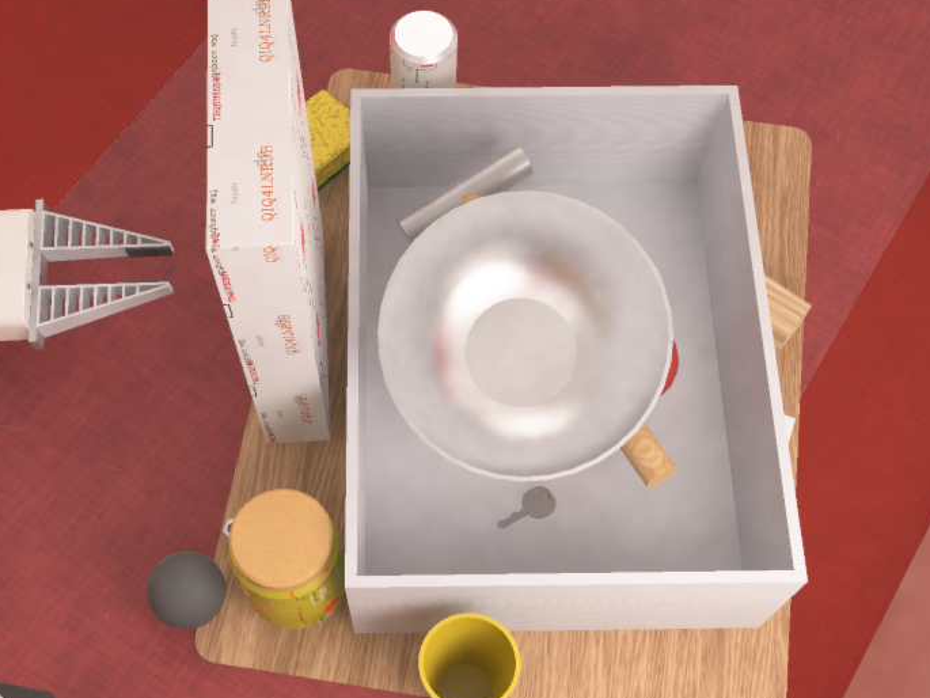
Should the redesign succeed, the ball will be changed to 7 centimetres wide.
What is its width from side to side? Probably around 5.5 centimetres.
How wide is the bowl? 19.7 centimetres wide.
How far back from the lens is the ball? 82.5 centimetres or so.
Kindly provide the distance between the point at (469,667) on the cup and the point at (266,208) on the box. I'd say 36.7 centimetres.
